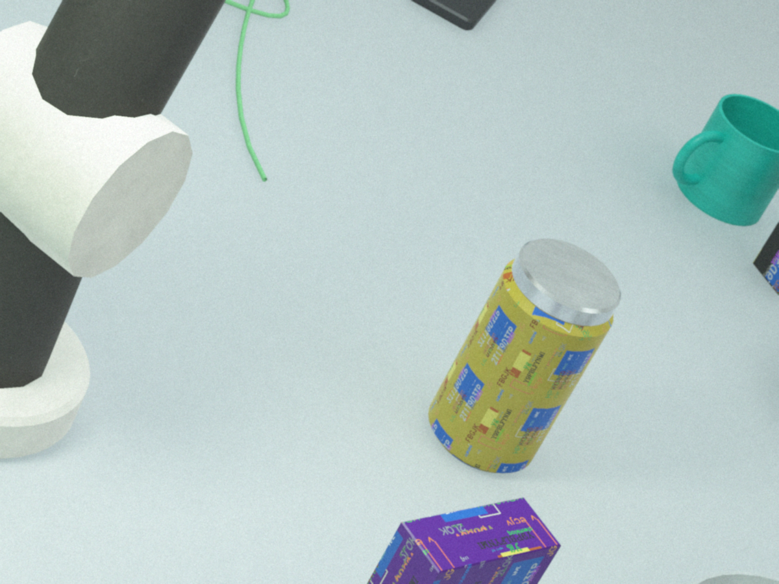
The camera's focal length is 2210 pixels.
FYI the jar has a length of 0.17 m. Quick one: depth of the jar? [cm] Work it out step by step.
Physical size = 17.0 cm (your figure)
Endpoints: (461, 461), (585, 250)
Size in pixels = √((585 − 461)² + (461 − 250)²) = 245 px
Distance from the camera = focal length × physical size ÷ size in pixels = 2210 × 17.0 ÷ 245 = 153.3 cm
